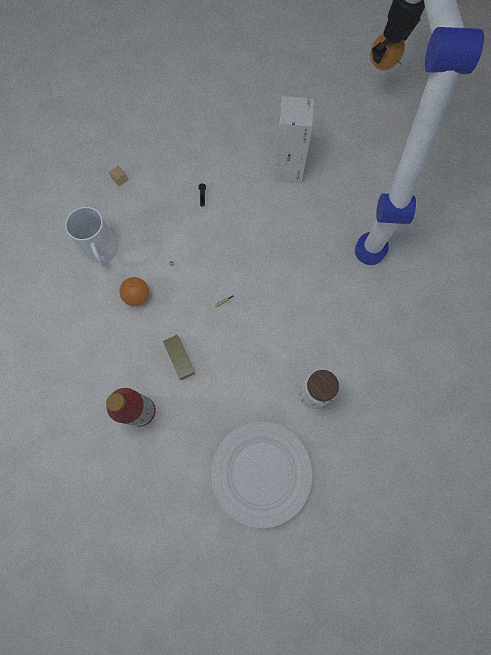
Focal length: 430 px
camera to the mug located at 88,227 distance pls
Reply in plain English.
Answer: The camera is 98.8 cm from the mug located at 88,227.
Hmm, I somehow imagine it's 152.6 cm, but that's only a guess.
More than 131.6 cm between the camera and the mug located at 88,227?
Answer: No
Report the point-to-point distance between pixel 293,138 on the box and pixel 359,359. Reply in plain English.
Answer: Roughly 49.3 cm.
